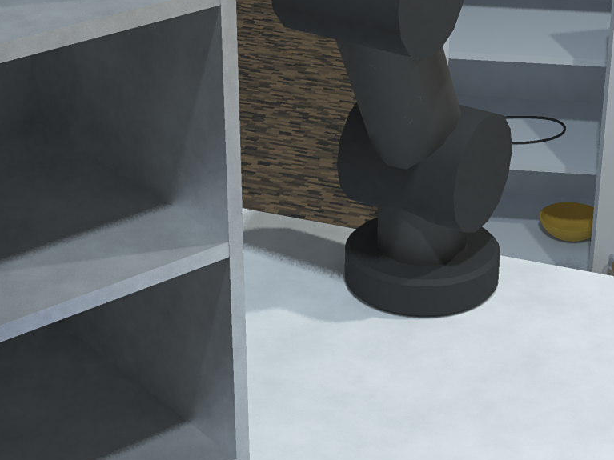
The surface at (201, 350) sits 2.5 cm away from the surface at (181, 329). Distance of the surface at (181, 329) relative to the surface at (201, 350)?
2.5 cm
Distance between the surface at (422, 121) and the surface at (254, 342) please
22.4 cm
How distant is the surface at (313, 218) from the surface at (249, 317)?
215.1 cm
